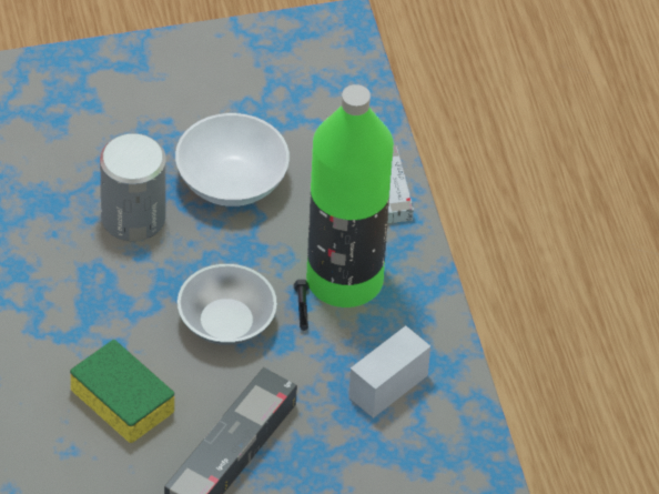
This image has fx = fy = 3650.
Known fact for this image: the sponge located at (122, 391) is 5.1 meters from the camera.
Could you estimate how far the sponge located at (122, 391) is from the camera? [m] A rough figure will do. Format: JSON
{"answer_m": 5.1}
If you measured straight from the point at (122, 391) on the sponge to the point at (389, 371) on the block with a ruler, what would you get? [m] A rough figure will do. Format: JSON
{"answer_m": 0.4}
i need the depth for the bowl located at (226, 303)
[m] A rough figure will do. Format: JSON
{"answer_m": 5.3}
